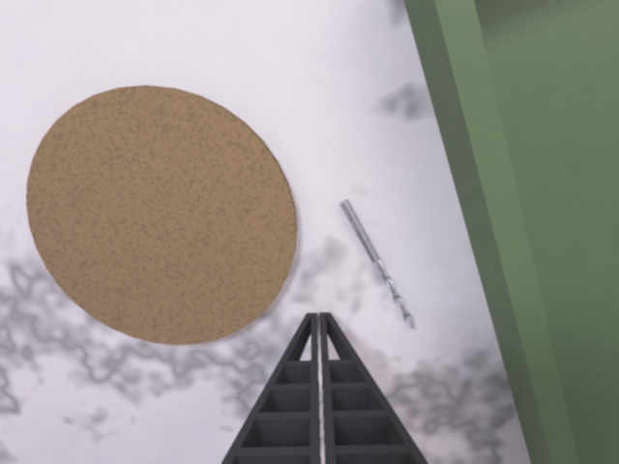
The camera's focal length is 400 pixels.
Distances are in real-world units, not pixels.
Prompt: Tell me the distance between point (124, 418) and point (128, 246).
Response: approx. 3.1 inches

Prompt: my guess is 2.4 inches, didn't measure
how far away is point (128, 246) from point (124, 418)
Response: approx. 3.1 inches

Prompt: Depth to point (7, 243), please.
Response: approx. 5.5 inches

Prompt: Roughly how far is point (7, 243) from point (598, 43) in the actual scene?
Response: approx. 7.6 inches

